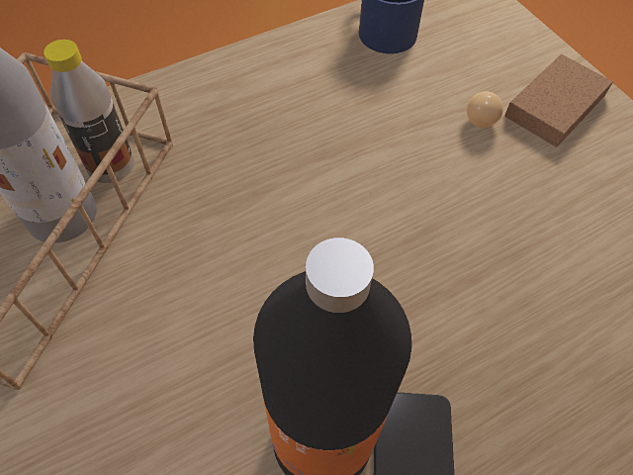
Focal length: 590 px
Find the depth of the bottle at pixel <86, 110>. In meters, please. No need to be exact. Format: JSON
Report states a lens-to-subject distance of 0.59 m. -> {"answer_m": 0.59}
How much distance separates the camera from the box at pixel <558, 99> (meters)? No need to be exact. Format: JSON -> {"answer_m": 0.73}
